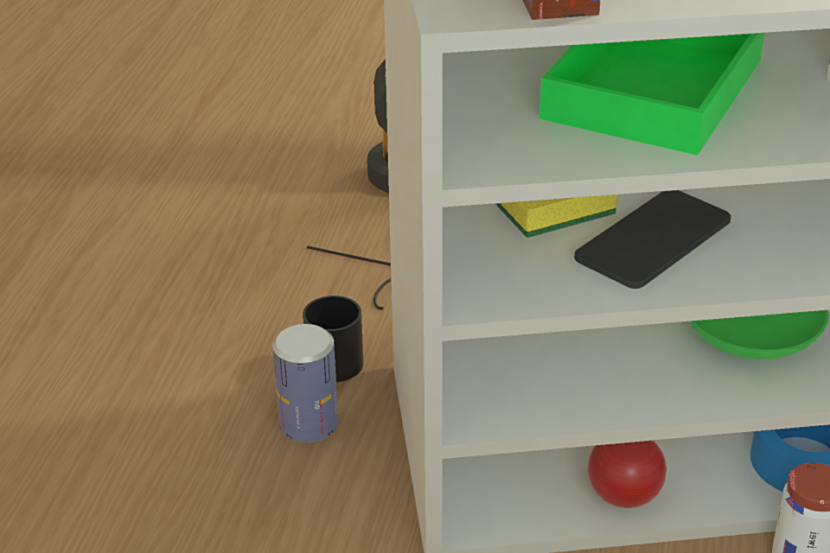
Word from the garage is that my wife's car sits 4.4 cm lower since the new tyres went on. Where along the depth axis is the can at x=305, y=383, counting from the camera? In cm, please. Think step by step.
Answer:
Real size ≈ 6.5 cm
Endpoints: (275, 386), (336, 381)
Size in pixels = √((336 - 275)² + (386 - 381)²) = 61 px
Focal length ≈ 1430 px
Distance from the camera = focal length × real size / size in pixels = 1430 × 6.5 / 61 = 152.4 cm
